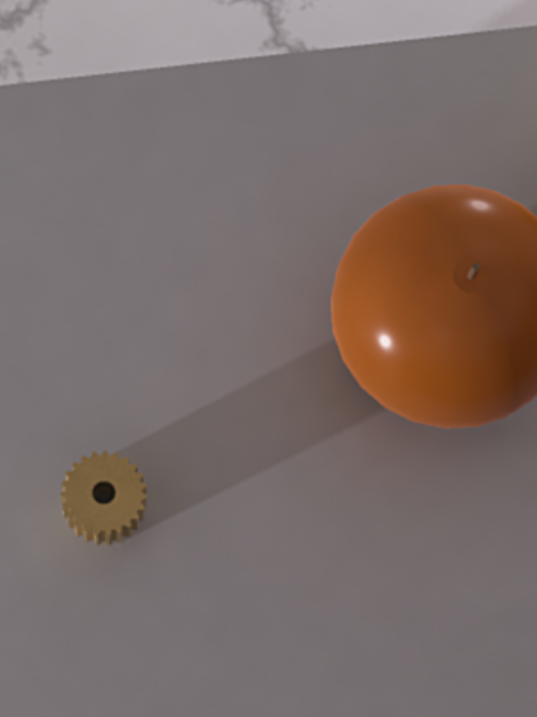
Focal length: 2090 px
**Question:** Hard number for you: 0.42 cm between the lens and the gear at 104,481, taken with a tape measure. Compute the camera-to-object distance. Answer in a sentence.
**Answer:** 0.42 cm can't be right. It looks like about 70.2 cm.

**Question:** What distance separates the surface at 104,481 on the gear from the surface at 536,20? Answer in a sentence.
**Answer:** It comes to 65.2 cm.

